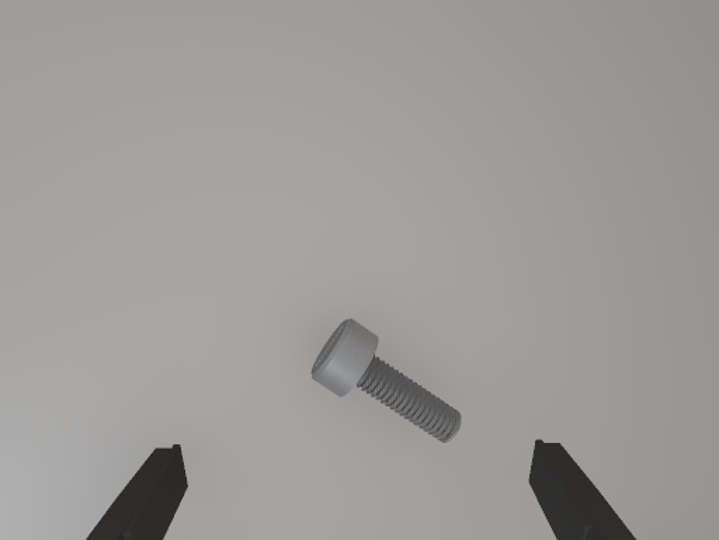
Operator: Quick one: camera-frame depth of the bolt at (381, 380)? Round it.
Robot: Maybe 0.13 metres.
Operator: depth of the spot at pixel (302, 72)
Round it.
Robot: 0.15 metres or so.
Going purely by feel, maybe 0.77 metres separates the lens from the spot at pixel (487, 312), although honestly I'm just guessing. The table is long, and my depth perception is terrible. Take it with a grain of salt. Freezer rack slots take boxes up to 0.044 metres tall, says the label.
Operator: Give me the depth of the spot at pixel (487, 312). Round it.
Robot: 0.15 metres, roughly.
